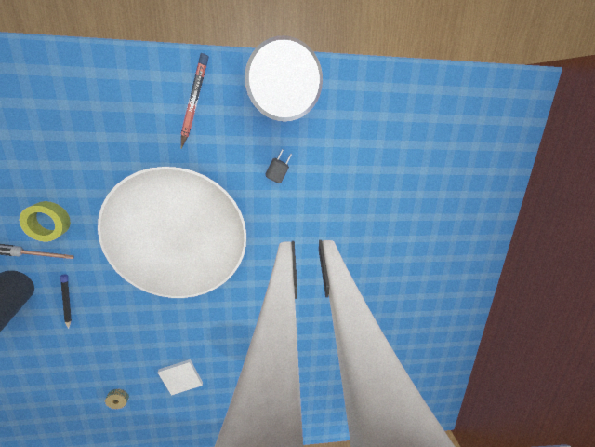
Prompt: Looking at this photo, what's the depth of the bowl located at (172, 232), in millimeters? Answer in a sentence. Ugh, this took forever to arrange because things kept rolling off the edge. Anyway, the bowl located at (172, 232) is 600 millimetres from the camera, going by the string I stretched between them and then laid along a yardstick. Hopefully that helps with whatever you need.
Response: The camera is 600 millimetres from the bowl located at (172, 232).

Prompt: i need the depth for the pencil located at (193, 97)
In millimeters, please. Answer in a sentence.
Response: It's 516 millimetres away.

